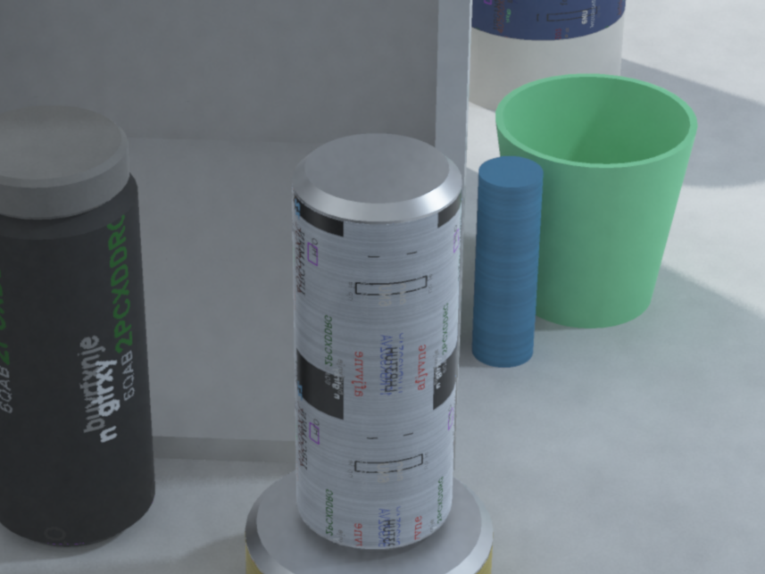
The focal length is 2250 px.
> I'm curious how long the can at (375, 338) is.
Roughly 13.9 cm.
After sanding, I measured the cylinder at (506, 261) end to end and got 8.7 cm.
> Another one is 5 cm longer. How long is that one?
That would be 13.7 cm.
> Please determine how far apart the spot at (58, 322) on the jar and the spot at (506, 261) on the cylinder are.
Straight line: 20.5 cm.
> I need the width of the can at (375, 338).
5.2 cm
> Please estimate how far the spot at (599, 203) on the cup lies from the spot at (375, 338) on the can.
I get 21.4 cm.
